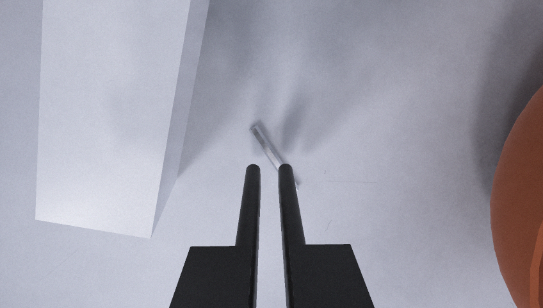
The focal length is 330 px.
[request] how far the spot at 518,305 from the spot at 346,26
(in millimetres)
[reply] approximately 129 millimetres
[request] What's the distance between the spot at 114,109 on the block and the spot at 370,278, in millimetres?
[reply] approximately 160 millimetres
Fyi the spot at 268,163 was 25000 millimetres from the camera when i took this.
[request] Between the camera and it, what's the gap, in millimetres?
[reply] About 160 millimetres, going by the photo. Is 25000 millimetres a typo?
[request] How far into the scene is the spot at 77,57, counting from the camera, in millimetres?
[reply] approximately 92 millimetres
